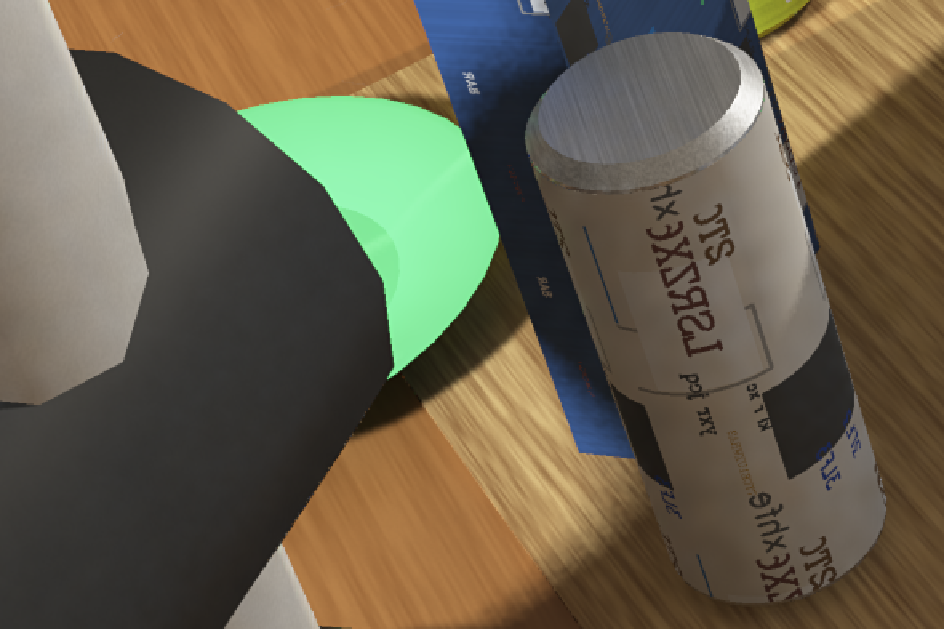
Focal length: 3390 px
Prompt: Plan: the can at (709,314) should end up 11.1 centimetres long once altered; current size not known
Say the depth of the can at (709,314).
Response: 72.8 centimetres.

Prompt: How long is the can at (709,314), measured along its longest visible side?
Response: 13.9 centimetres.

